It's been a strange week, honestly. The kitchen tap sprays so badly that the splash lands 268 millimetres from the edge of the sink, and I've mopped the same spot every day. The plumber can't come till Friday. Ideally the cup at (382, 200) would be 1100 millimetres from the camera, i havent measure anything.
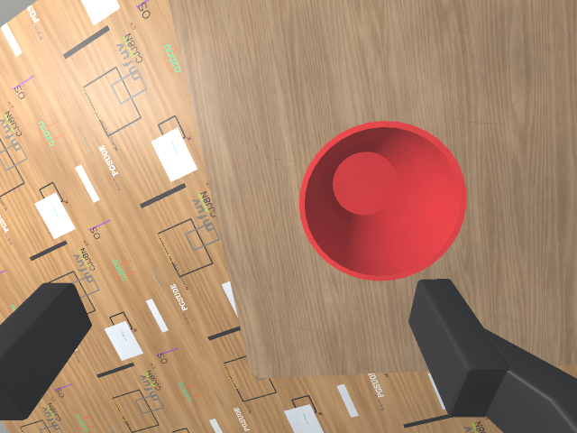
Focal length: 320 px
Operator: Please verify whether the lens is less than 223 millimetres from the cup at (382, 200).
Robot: no
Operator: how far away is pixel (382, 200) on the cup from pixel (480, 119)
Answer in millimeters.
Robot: 95
